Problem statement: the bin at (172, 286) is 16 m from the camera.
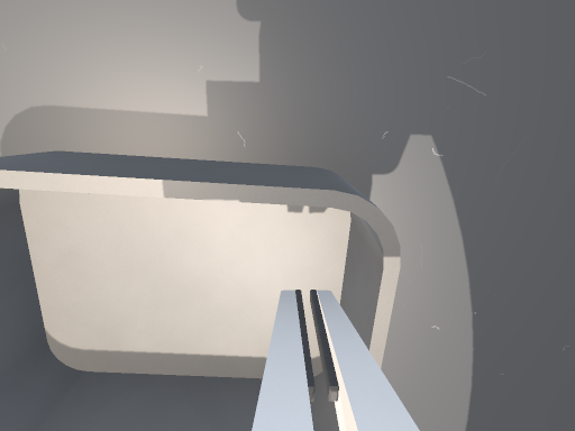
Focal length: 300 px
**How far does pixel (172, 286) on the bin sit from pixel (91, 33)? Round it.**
around 12 cm

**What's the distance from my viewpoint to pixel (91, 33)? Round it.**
around 13 cm

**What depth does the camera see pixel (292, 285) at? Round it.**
around 16 cm

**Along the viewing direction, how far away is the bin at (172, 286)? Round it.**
Roughly 16 cm. The 16 m figure must have the wrong number or unit.

